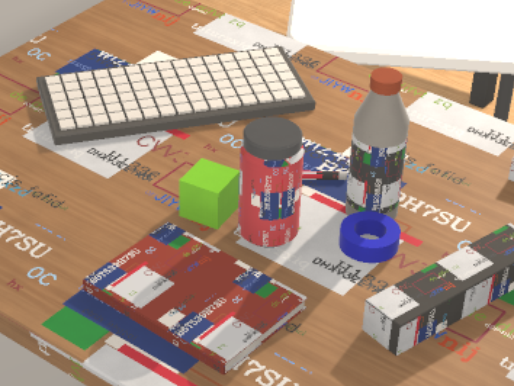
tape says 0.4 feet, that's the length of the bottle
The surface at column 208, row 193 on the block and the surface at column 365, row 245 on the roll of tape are 0.4 feet apart.
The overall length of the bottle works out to 0.4 feet.
